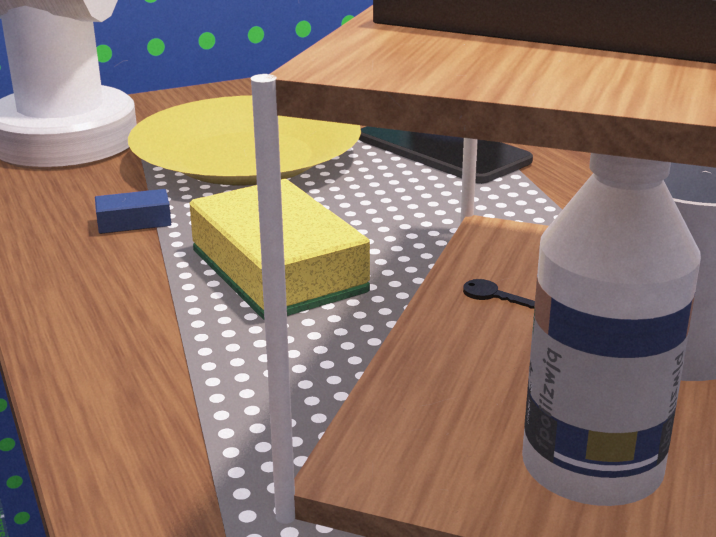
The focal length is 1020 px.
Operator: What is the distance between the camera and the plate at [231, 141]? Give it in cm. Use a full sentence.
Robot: The plate at [231, 141] sits 84.6 centimeters from the camera.
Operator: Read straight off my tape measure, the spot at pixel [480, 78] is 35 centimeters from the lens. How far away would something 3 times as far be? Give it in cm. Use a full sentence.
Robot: Going by the figure you gave, it's 105 centimeters.
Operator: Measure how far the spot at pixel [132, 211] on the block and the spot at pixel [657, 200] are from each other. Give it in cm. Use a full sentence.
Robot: The 3D distance between the spot at pixel [132, 211] on the block and the spot at pixel [657, 200] comes to 40.6 centimeters.
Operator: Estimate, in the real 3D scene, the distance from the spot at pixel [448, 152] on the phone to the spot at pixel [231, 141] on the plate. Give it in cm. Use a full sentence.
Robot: Taking depth into account, the spot at pixel [448, 152] on the phone and the spot at pixel [231, 141] on the plate are 17.9 centimeters apart.
